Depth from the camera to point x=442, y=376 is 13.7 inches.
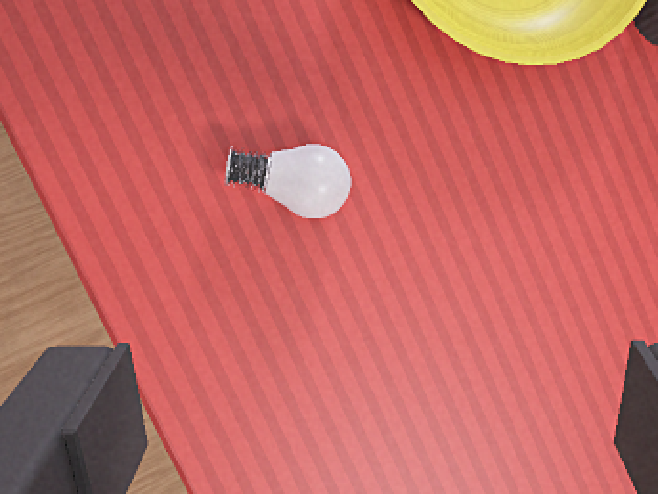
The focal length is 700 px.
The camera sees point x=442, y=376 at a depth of 13.7 inches.
